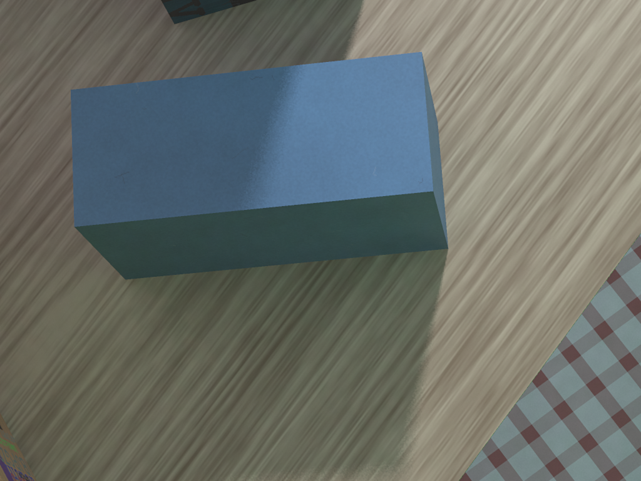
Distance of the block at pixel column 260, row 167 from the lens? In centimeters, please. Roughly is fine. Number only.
47
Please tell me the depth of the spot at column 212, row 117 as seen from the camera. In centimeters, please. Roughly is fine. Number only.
48
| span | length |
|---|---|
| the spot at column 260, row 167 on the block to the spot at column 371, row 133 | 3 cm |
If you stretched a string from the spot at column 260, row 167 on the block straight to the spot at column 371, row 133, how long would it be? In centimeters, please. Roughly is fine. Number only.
3
